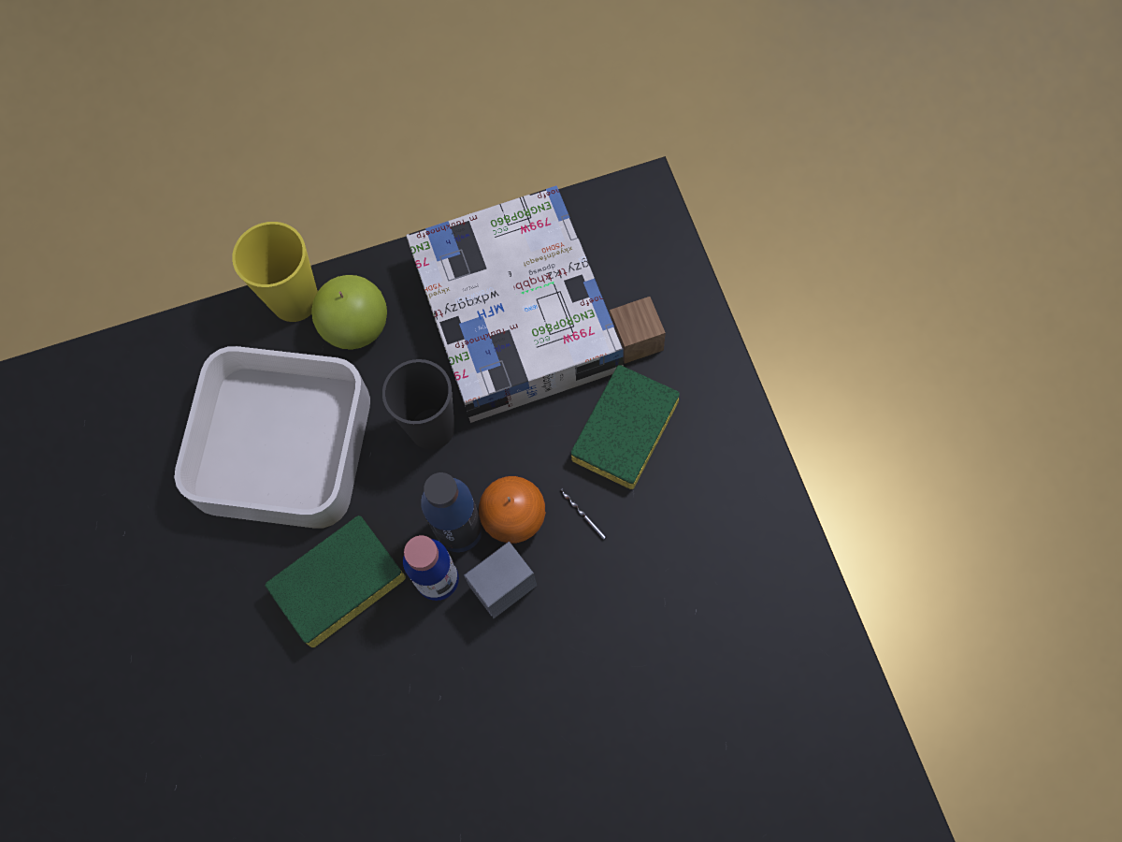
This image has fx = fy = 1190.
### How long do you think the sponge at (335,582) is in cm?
11.4 centimetres

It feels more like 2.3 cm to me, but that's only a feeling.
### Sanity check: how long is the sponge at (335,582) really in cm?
11.4 centimetres

